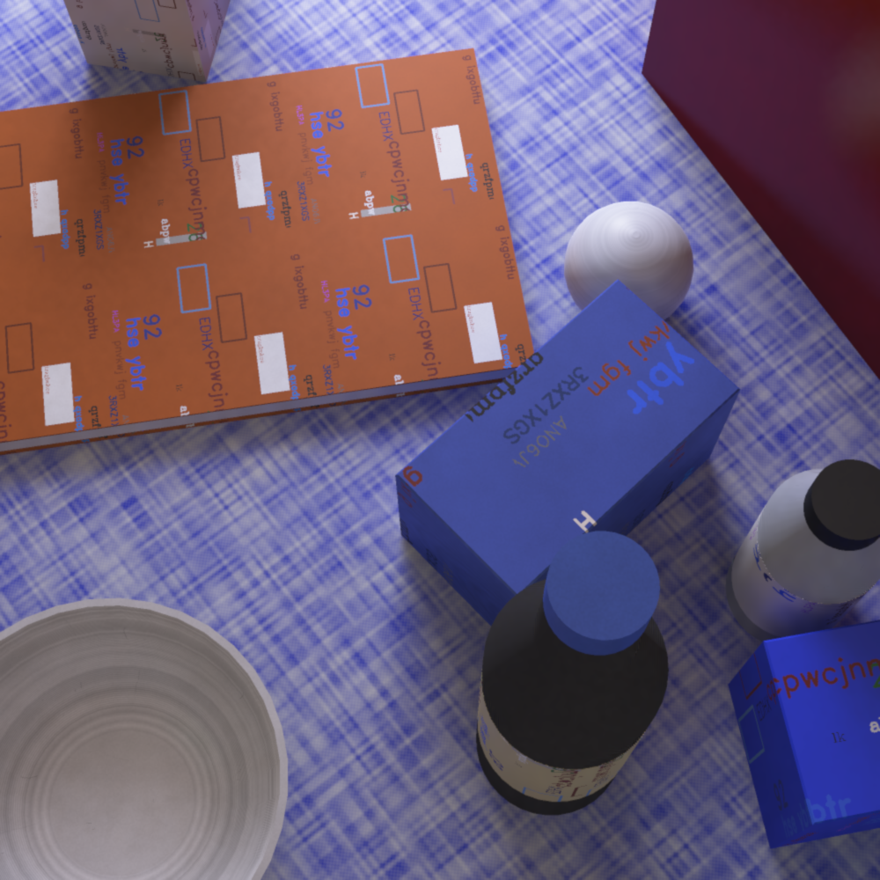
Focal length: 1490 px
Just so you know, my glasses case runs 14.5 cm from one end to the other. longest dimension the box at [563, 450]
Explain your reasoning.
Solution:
Depth ~ 60.6 cm
Edge pixels: (437, 570), (691, 346)
Size in pixels = sqrt((691 - 437)**2 + (570 - 346)**2) = 339 px
True size = depth * size in pixels / focal length = 60.6 * 339 / 1490 = 13.8 cm
